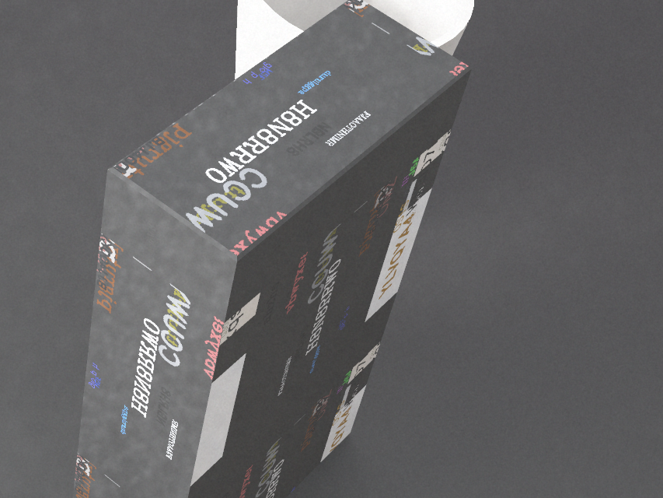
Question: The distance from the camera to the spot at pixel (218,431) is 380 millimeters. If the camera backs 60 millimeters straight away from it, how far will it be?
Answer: 440 millimeters

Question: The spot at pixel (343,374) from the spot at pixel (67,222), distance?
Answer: about 142 millimeters

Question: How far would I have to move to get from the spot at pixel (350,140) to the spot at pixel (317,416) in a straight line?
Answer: about 124 millimeters

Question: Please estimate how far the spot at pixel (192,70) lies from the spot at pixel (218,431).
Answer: about 256 millimeters

